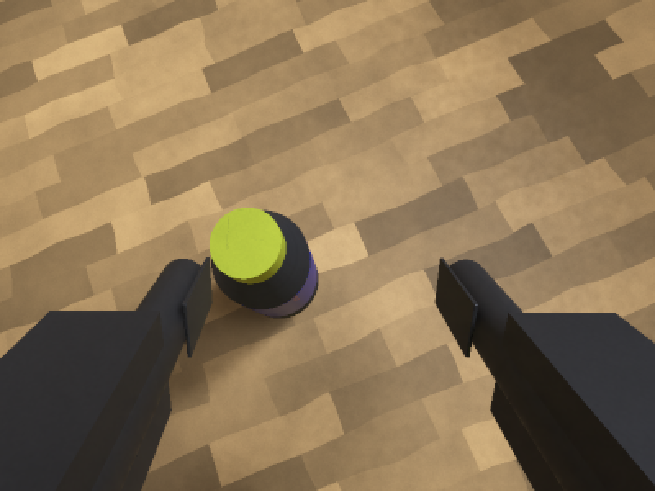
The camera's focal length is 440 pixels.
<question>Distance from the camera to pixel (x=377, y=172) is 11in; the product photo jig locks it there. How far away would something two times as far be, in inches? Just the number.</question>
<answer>22</answer>
